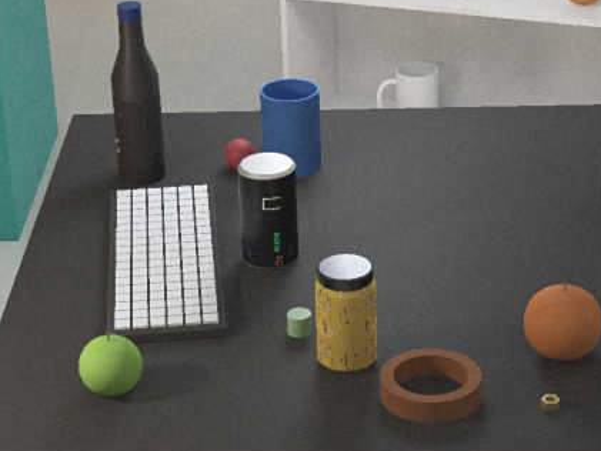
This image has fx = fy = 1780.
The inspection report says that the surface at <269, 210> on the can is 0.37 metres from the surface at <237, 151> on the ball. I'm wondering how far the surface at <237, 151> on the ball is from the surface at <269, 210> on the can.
0.37 metres
